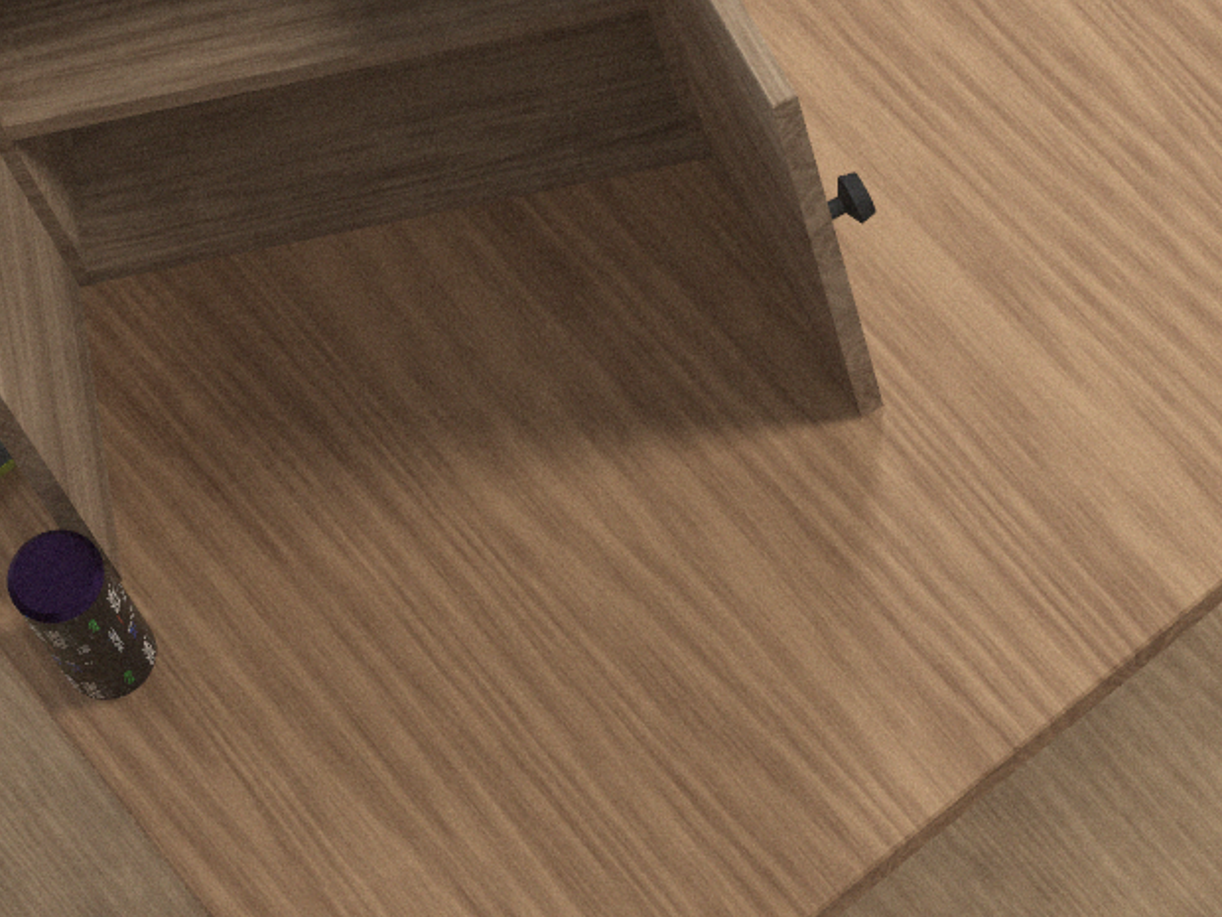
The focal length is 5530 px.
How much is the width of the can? 0.05 meters
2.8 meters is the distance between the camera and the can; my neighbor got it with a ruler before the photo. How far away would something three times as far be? 8.4 meters
